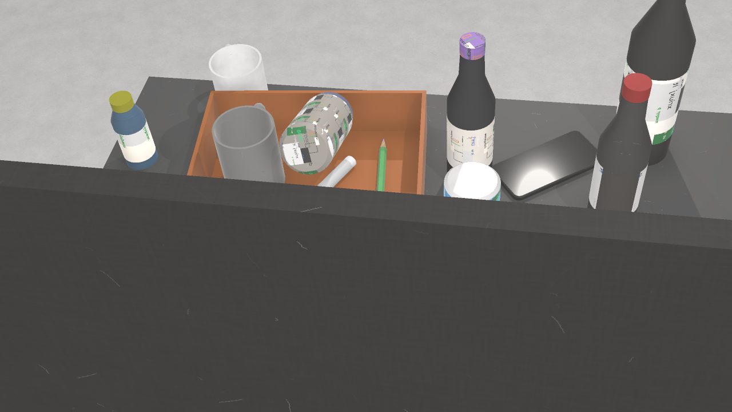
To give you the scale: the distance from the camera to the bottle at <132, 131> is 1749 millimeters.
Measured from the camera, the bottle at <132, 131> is 1749 millimeters away.
